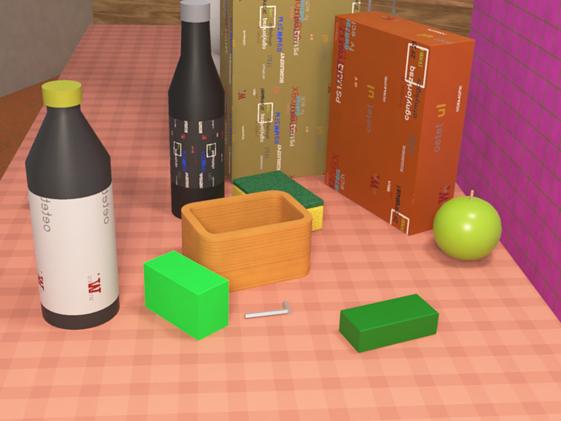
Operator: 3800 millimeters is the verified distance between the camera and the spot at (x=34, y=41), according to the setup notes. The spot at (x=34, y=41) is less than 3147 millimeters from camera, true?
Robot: no
